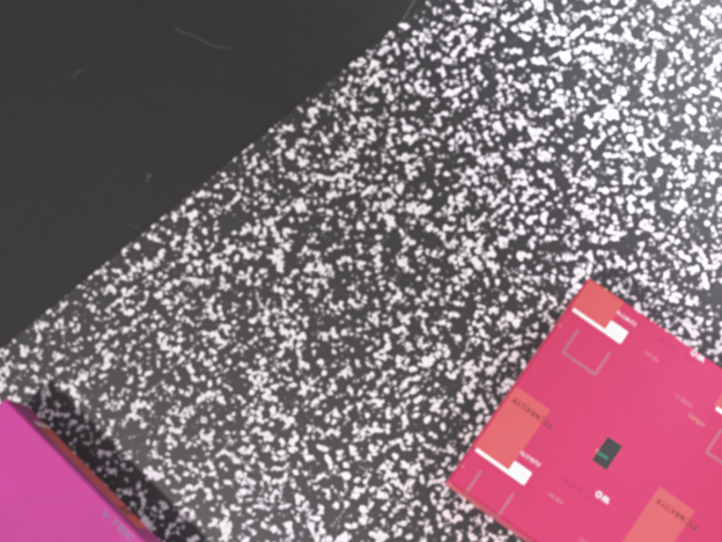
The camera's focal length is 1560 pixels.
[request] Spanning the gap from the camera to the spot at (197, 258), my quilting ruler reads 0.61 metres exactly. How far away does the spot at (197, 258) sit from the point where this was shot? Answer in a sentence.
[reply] It's 0.61 metres, as stated.
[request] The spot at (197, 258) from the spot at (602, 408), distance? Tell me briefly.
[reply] 0.168 metres
